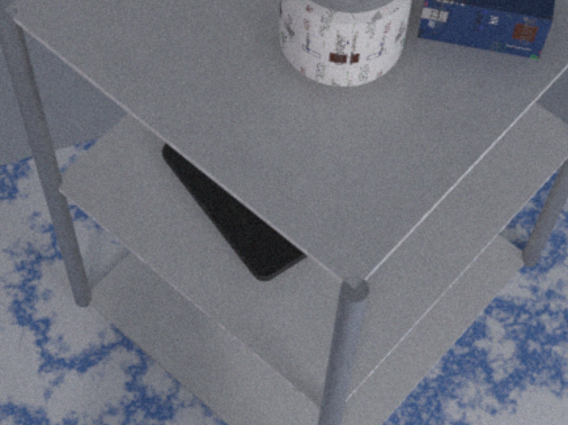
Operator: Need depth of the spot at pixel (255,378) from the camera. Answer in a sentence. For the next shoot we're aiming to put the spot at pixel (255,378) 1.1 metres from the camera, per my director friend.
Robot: The spot at pixel (255,378) is at a depth of 1.295 metres.
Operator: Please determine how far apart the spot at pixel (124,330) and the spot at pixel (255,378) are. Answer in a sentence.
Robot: In the real scene, the spot at pixel (124,330) and the spot at pixel (255,378) are separated by 0.145 metres, point to point.
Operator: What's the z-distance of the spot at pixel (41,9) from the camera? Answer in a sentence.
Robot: The camera sees the spot at pixel (41,9) at a depth of 0.895 metres.
